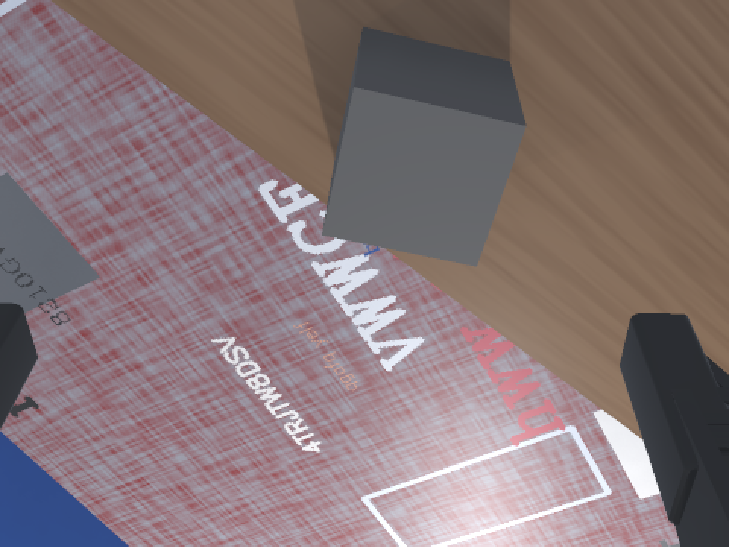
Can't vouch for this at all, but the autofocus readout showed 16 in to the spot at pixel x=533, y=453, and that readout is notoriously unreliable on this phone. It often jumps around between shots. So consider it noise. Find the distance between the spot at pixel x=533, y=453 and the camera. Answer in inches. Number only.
15.5

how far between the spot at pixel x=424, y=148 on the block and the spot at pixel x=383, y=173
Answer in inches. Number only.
0.6

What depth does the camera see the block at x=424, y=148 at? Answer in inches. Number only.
9.7

